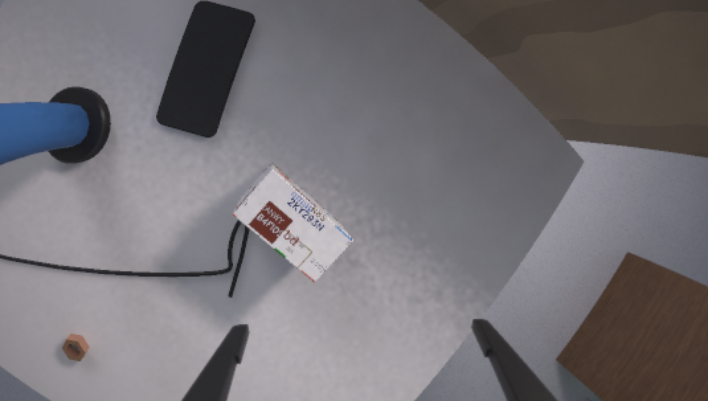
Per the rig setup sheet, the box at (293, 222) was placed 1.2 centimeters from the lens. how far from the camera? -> That 1.2 centimeters doesn't fit this picture. I'd estimate 37.1 centimeters.
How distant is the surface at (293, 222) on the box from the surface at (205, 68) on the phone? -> 20.2 centimeters.
